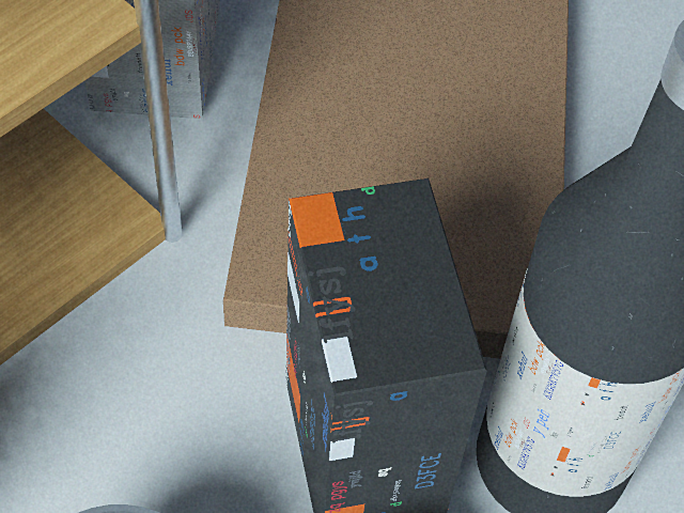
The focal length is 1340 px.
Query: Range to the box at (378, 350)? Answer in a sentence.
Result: I'd estimate 50.7 centimeters.
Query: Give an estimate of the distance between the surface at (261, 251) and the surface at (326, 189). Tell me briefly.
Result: ~5.2 centimeters
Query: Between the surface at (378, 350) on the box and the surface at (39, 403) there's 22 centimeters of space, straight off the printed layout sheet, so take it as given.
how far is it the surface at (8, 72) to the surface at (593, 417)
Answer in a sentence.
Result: It comes to 26.7 centimeters.
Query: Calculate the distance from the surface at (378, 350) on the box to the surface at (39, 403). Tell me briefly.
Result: Straight line: 22 centimeters.
